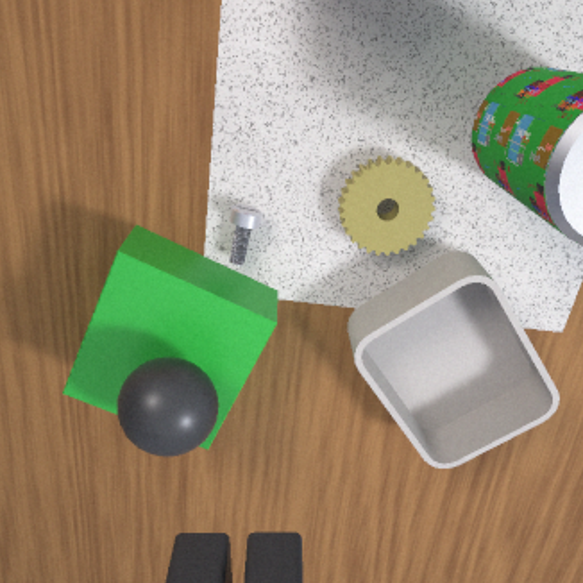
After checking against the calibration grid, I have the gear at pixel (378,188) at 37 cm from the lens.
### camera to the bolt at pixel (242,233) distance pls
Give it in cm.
38.1 cm

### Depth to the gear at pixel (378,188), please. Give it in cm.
37 cm

